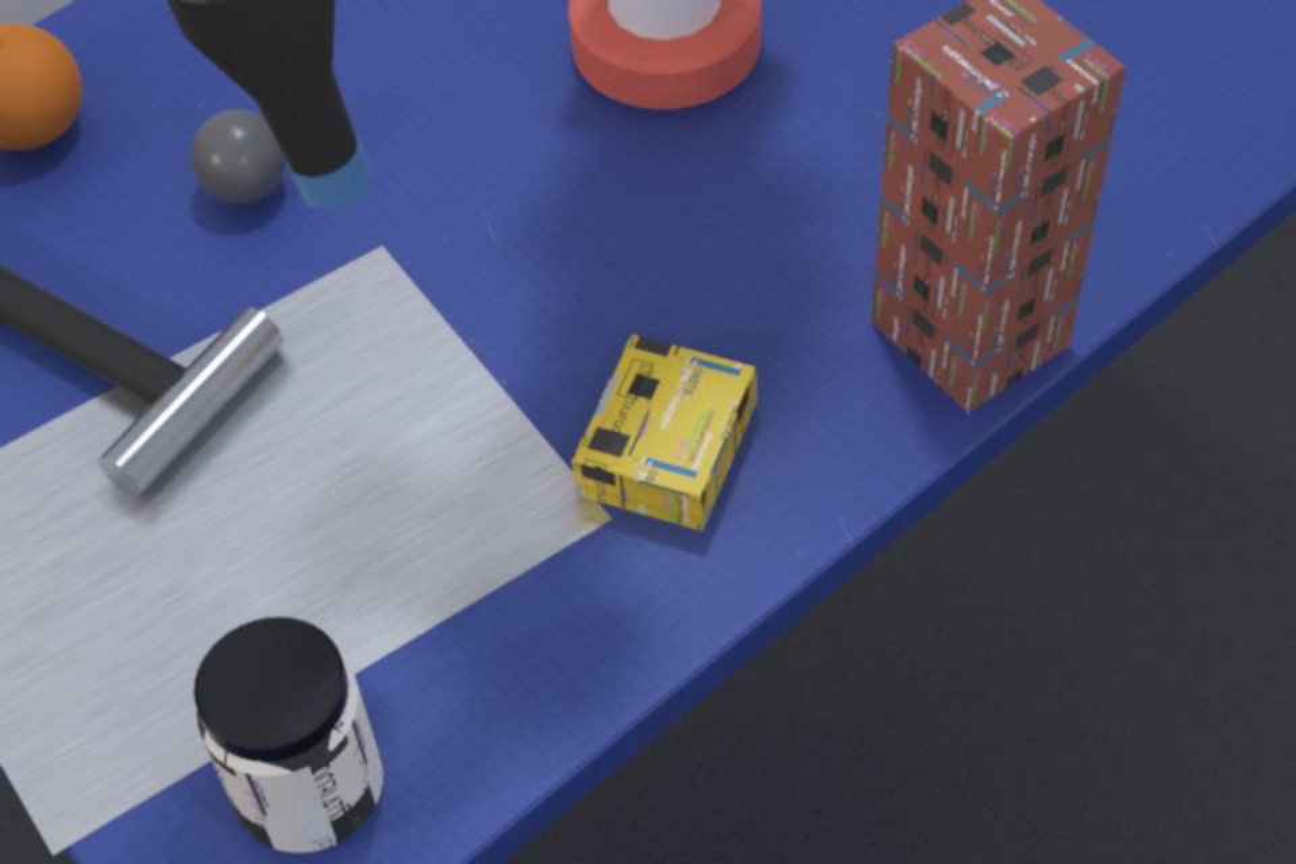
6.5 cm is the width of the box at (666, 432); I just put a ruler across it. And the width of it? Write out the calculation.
True span = 6.5 cm, as given
So the width is 6.5 cm.
